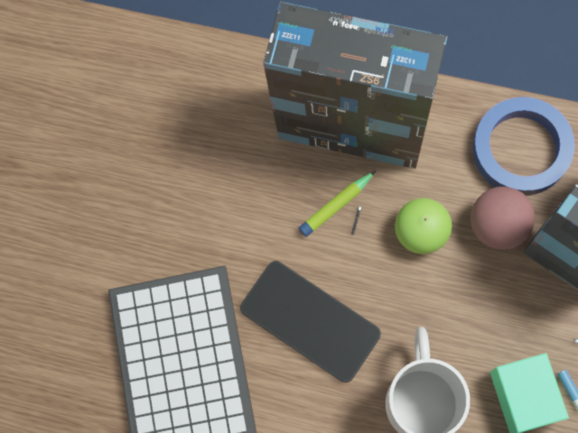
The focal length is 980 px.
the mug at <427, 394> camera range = 102 cm
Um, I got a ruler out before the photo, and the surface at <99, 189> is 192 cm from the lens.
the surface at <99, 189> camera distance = 192 cm
